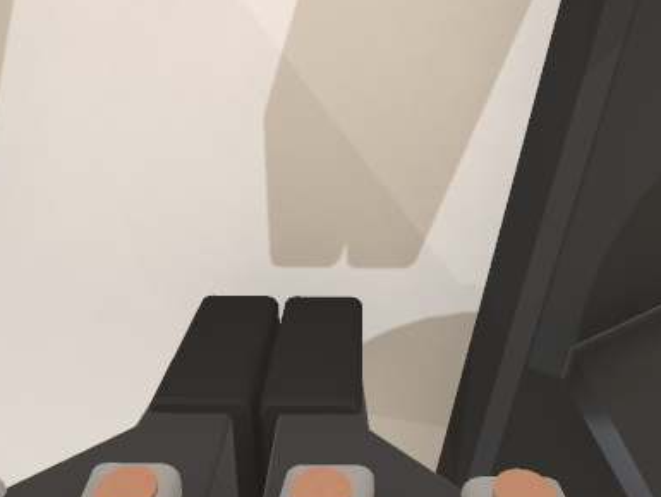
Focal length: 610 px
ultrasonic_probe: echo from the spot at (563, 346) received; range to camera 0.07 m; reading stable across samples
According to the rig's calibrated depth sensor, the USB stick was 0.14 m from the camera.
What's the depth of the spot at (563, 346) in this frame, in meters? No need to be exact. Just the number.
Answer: 0.07
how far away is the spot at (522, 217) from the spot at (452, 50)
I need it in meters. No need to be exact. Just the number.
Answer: 0.02
